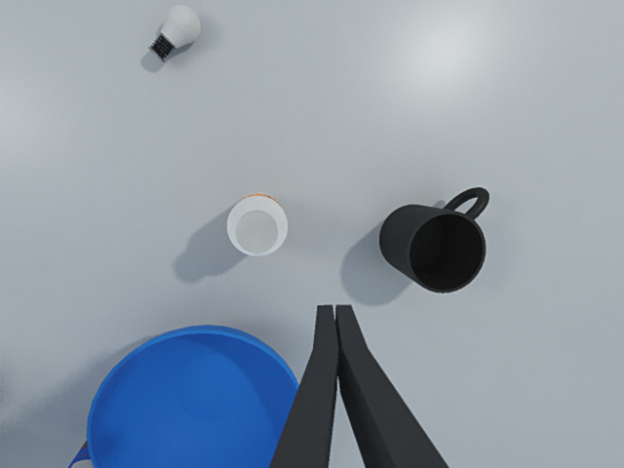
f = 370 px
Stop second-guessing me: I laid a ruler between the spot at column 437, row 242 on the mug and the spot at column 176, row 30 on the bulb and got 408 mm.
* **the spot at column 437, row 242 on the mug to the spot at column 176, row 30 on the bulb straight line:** 408 mm
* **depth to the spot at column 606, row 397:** 590 mm
